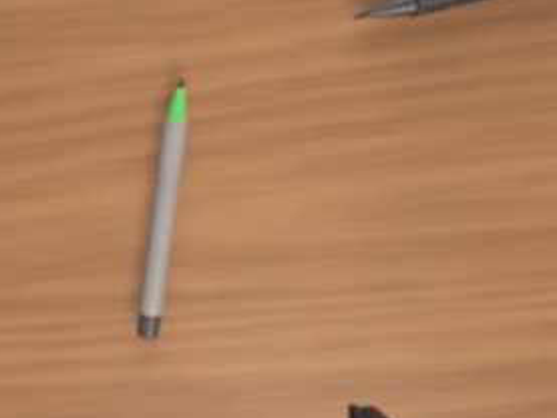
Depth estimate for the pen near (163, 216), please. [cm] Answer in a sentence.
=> The pen near (163, 216) sits about 21.4 cm away.
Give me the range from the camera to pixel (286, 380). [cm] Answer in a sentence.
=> That's 24.7 cm.
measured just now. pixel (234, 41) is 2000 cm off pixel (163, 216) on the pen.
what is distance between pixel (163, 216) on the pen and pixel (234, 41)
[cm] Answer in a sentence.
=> I think there's been a mix-up: it looks like 7.1 cm, not 2000 cm.
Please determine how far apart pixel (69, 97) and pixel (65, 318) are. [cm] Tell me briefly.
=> Roughly 9 cm.
